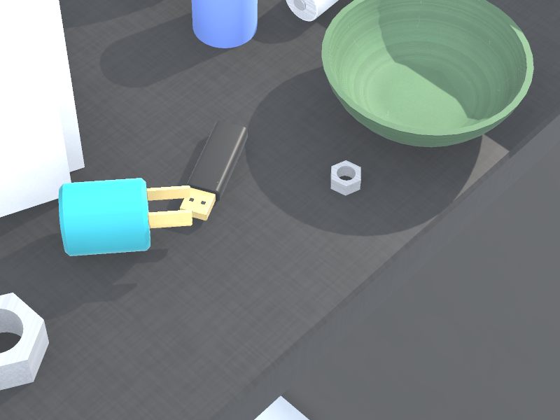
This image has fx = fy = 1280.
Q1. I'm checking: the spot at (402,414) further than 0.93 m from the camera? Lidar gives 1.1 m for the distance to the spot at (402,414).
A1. yep

